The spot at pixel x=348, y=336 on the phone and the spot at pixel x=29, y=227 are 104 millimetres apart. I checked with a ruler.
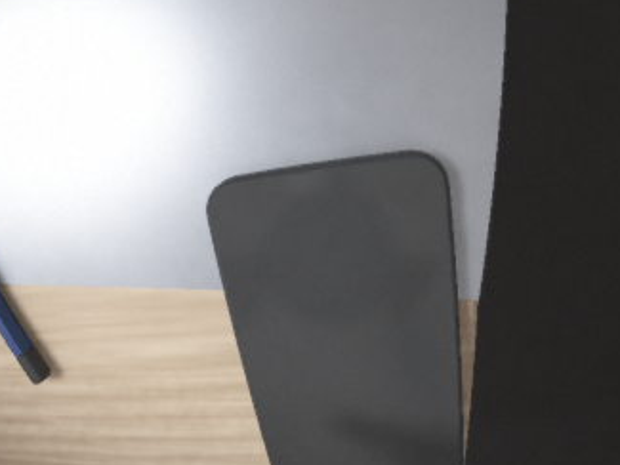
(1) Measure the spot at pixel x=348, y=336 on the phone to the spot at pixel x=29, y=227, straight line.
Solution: 104 millimetres
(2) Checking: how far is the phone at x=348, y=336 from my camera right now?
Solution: Around 139 millimetres
